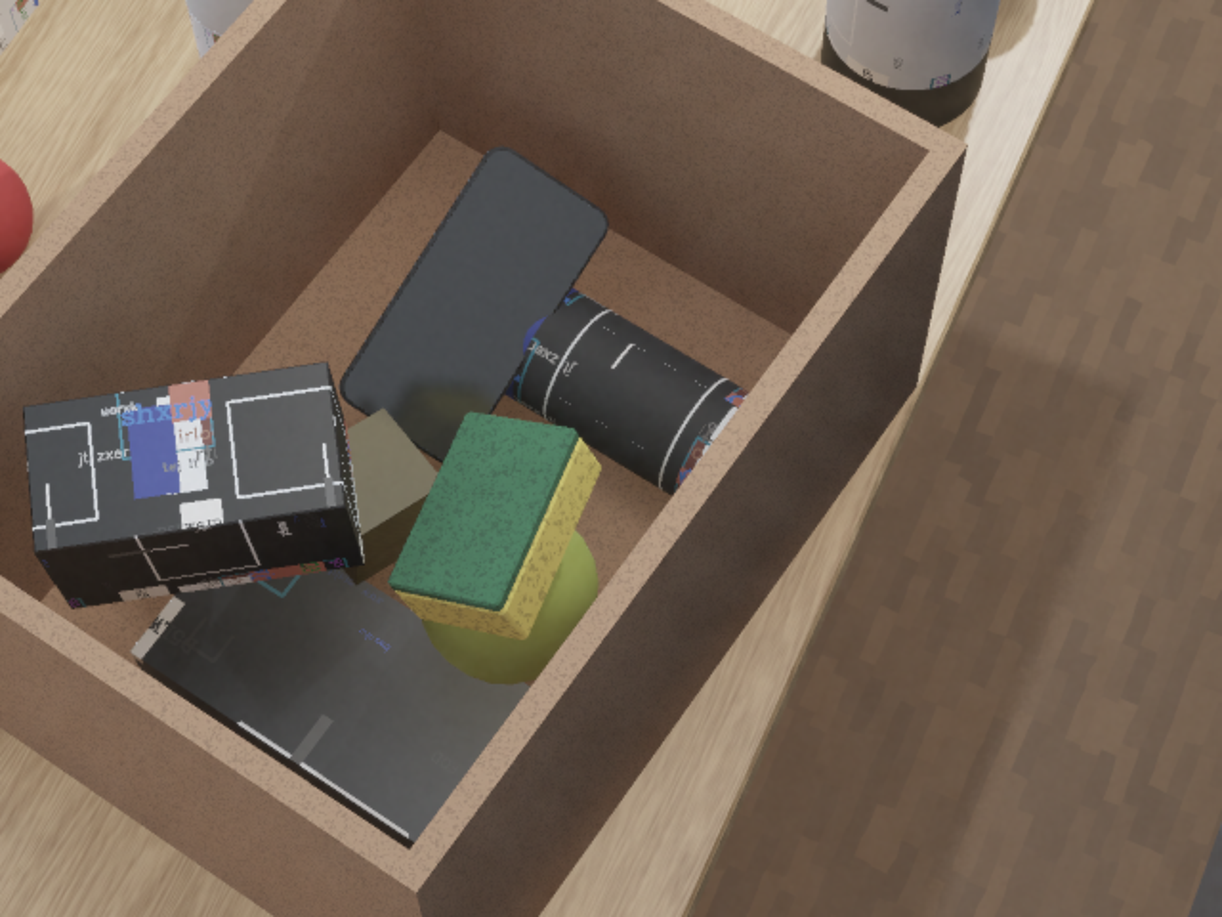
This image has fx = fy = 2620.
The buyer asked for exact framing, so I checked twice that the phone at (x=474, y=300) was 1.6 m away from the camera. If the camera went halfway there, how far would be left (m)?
0.8 m
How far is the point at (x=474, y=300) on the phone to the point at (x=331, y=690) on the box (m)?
approximately 0.255 m
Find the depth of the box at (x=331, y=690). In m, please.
approximately 1.531 m
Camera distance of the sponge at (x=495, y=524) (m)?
approximately 1.415 m
